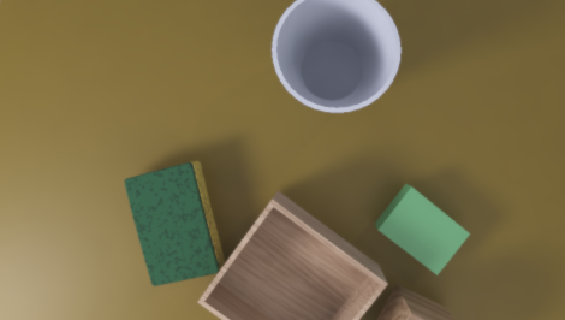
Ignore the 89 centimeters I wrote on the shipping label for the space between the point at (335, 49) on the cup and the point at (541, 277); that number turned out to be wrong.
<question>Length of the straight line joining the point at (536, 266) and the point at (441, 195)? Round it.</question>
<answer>about 12 centimeters</answer>
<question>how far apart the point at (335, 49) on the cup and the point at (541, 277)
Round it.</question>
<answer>about 29 centimeters</answer>
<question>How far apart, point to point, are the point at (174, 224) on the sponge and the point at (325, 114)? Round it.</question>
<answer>about 16 centimeters</answer>
